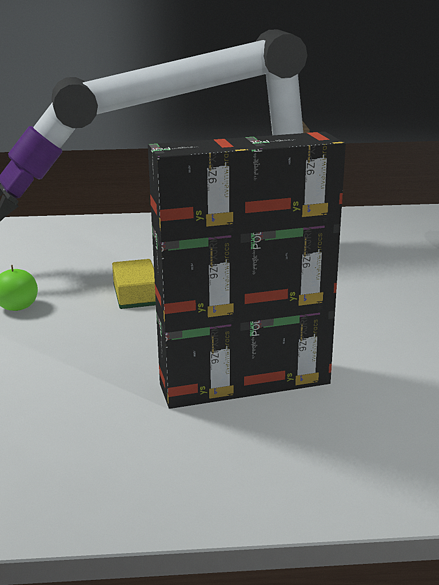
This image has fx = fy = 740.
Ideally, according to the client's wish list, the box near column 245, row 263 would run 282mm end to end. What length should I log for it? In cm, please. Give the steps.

Distance ≈ 85.9 cm
Edges: (246, 137), (259, 394)
Apparent span = √((259 - 246)² + (394 - 137)²) = 257 px
Actual span = distance · apparent span / focal length = 85.9 · 257 / 740 = 29.8 cm
